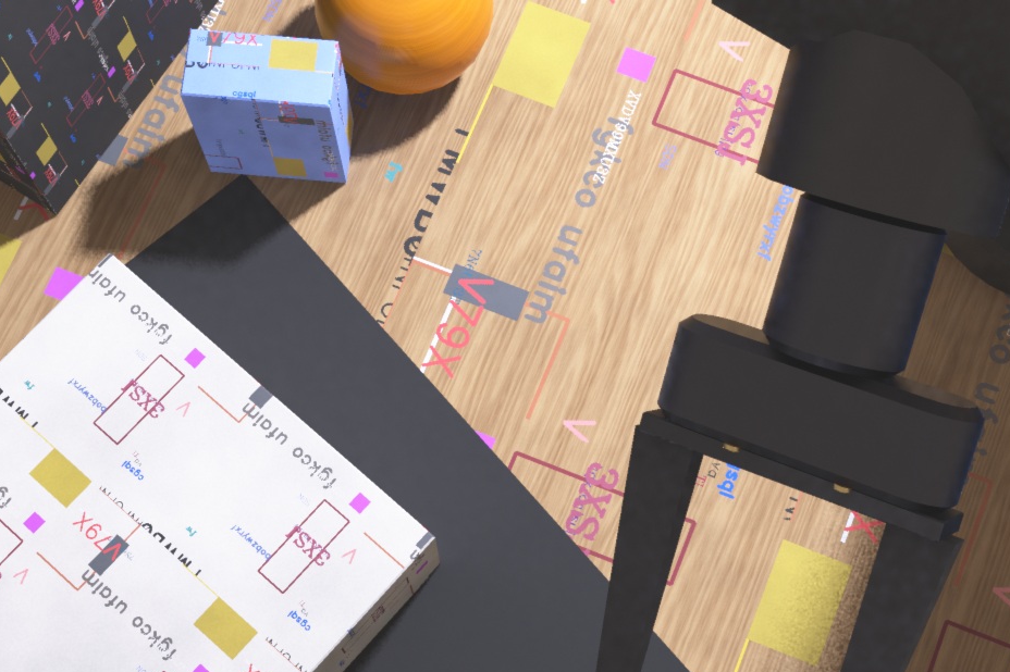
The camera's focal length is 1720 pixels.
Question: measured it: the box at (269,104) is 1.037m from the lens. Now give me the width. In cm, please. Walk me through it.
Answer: Distance from the camera ~ 103.7 cm (given)
Opposite edges: (182, 98), (351, 112)
Apparent span = sqrt((351 - 182)**2 + (112 - 98)**2) = 170 px
True span = distance from the camera * apparent span / focal length = 103.7 * 170 / 1720 = 10.2 cm
